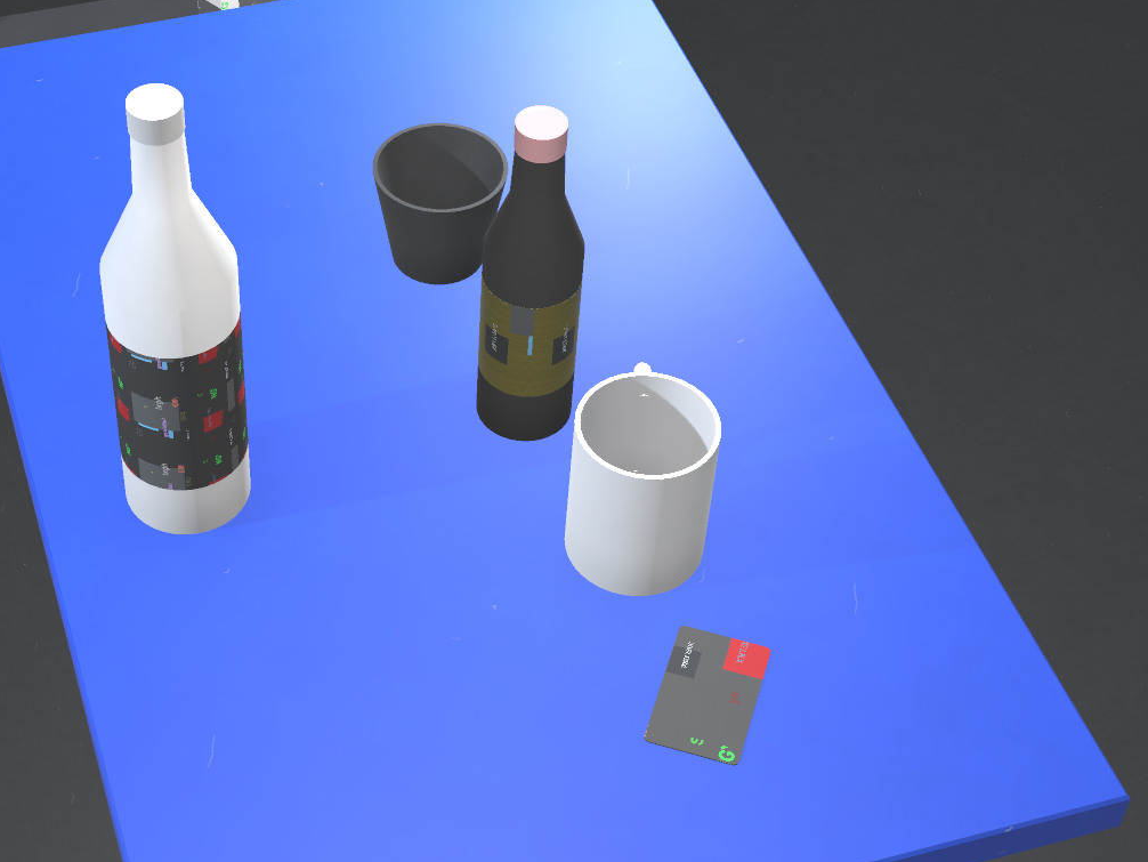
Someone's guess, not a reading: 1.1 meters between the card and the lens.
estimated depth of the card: 1.3 meters
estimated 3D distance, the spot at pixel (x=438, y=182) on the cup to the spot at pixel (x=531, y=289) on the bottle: 0.2 meters
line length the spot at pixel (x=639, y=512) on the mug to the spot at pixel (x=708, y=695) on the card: 0.1 meters
